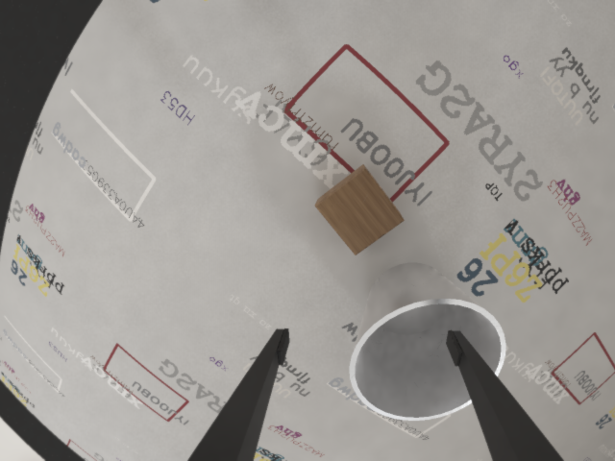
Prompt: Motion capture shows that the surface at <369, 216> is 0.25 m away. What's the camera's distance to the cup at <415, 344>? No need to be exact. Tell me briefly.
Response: The depth is 0.29 m.

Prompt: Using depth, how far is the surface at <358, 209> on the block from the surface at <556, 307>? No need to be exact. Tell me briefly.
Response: It comes to 0.25 m.

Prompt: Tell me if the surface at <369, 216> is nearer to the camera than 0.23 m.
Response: Nope.

